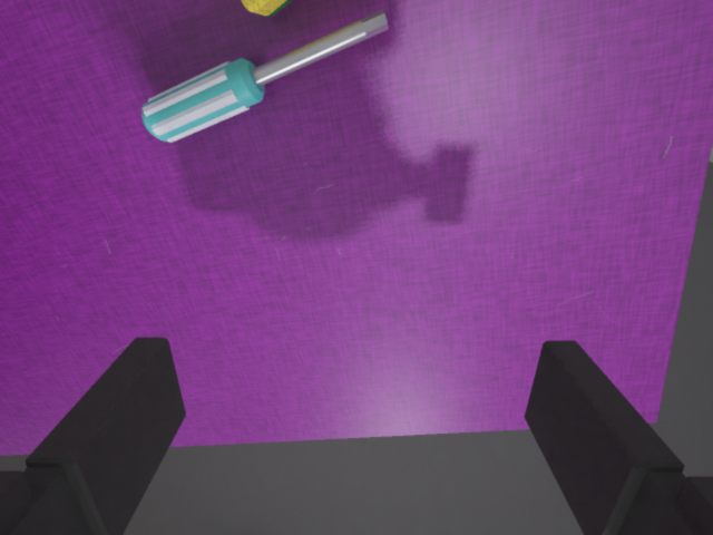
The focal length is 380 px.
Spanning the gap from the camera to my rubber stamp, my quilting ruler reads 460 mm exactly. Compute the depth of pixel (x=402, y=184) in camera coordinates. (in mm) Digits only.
210
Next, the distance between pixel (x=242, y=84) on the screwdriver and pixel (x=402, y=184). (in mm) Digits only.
93
